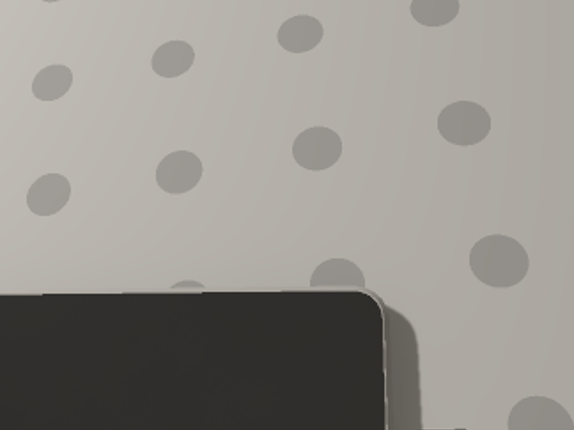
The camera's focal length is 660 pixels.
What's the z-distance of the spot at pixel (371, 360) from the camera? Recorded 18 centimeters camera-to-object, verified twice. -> 18 centimeters from the camera.
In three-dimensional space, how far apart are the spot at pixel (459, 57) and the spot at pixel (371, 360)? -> I get 11 centimeters.
